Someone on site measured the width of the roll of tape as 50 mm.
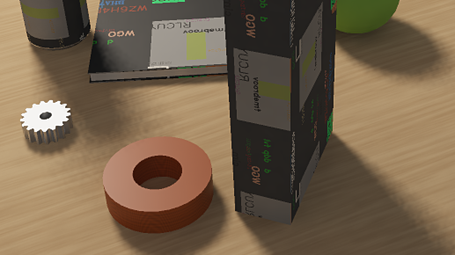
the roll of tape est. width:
50 mm.
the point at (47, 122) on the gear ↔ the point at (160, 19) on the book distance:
112 mm.
